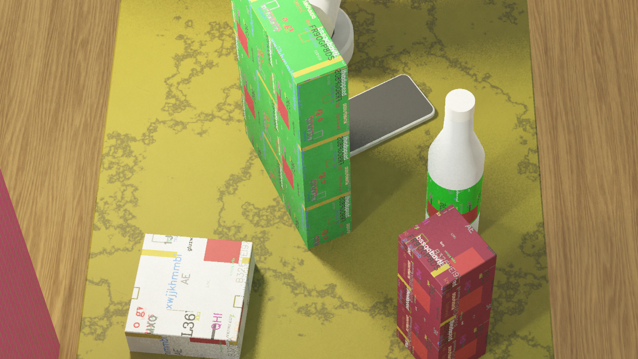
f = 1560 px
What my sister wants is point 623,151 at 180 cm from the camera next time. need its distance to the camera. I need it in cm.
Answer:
About 297 cm.
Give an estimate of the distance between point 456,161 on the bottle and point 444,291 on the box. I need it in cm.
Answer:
About 18 cm.
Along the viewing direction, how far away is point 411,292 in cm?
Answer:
About 158 cm.
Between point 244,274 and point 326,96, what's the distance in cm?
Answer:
About 25 cm.
